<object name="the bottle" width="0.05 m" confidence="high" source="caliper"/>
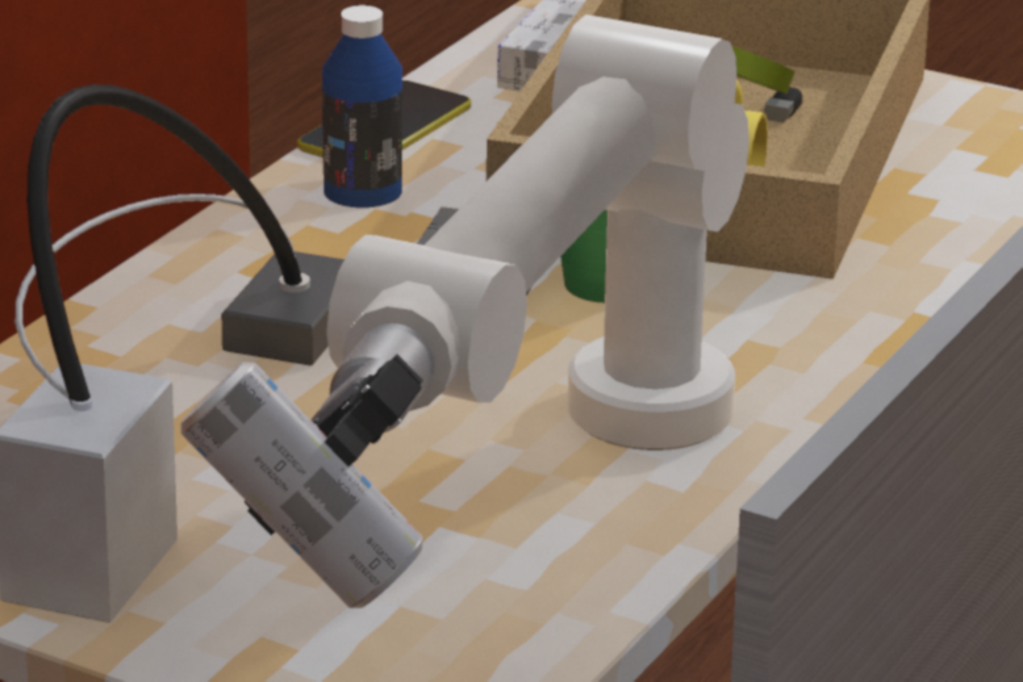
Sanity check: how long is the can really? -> It's 0.11 m long.
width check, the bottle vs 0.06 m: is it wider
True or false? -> False.
